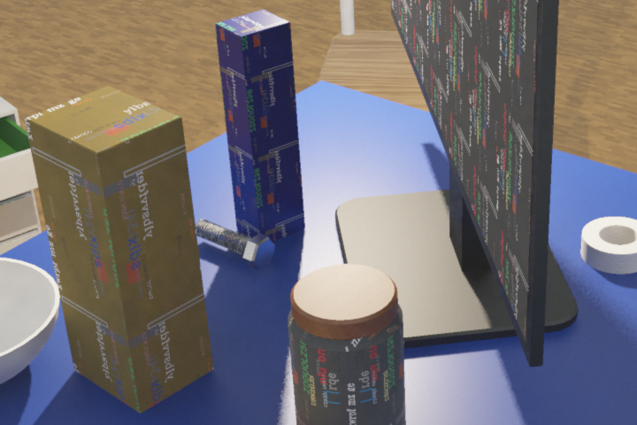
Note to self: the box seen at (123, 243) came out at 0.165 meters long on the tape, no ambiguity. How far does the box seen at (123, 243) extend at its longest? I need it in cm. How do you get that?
Real span = 16.5 cm (as stated)
There's nothing to calculate: the length is 16.5 cm.
